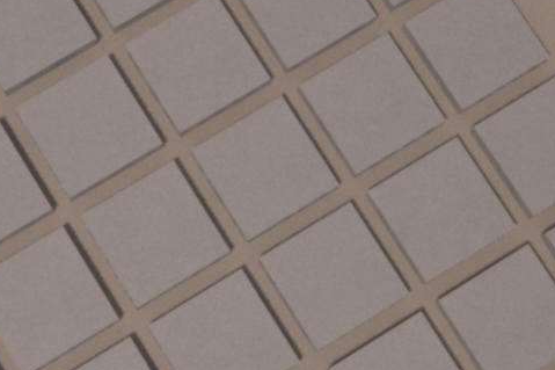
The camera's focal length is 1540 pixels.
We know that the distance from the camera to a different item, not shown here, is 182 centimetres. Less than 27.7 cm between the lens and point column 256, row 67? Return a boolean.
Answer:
True
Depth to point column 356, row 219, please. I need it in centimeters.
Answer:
22.7
